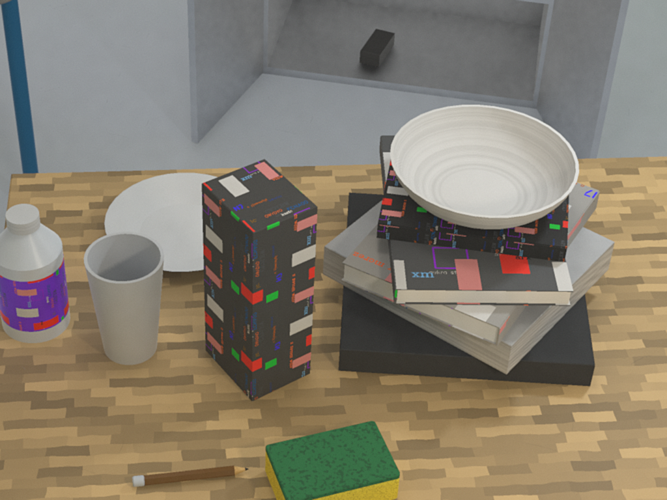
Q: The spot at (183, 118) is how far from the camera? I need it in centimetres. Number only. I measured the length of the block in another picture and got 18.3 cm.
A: 272.8
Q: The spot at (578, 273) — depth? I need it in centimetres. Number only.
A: 132.4
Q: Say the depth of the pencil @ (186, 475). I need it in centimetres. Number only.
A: 119
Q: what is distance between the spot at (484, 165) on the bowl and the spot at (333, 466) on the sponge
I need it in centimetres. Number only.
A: 35
